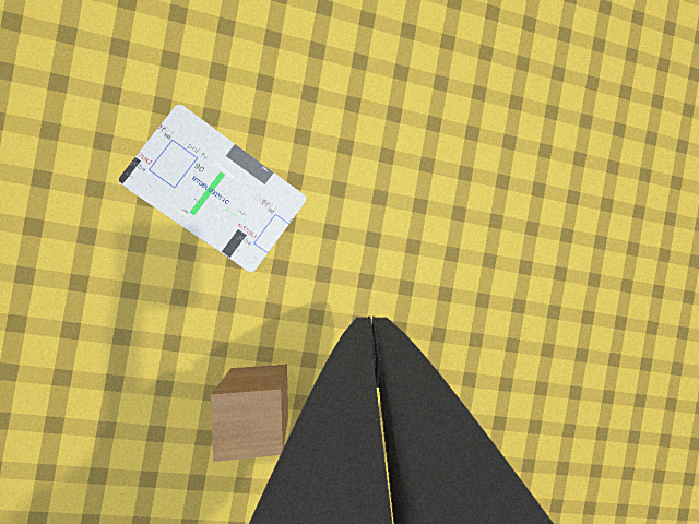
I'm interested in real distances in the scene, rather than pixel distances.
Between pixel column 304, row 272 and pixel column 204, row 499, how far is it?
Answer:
Around 14 centimeters.
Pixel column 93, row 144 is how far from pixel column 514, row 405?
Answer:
Around 29 centimeters.
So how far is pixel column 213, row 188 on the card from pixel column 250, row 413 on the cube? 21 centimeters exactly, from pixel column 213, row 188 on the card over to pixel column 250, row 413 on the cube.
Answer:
21 centimeters.
